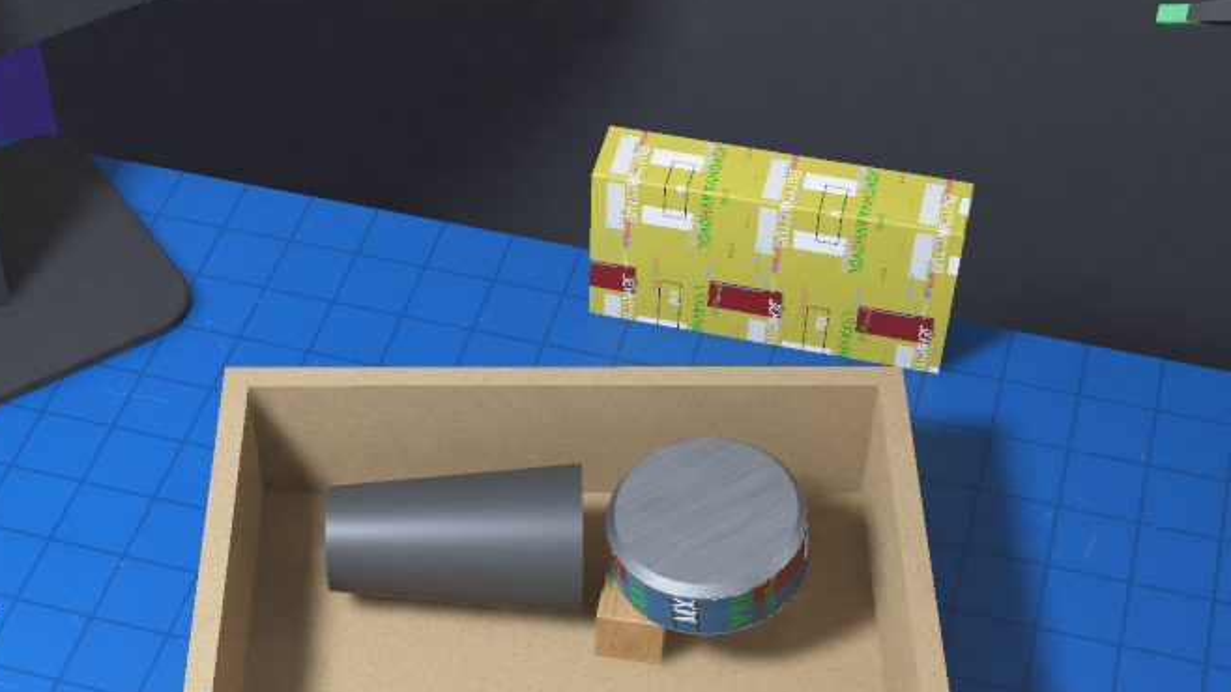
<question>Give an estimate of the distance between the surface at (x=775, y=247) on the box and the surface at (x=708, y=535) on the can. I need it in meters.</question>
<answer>0.188 m</answer>
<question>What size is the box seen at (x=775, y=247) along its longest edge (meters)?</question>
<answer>0.173 m</answer>
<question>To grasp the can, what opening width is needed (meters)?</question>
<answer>0.082 m</answer>
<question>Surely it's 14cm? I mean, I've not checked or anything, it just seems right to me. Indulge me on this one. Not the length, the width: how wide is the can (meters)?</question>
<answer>0.082 m</answer>
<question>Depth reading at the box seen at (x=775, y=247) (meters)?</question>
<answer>1.059 m</answer>
